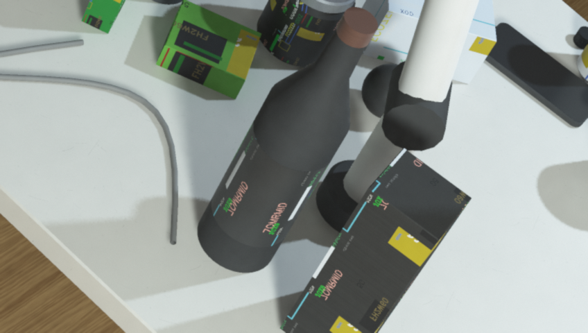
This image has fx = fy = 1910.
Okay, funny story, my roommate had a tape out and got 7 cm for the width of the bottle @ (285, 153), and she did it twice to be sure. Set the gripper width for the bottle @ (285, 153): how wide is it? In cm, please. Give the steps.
True size = 7.0 cm (your figure)
There's nothing to calculate: the width is 7.0 cm.
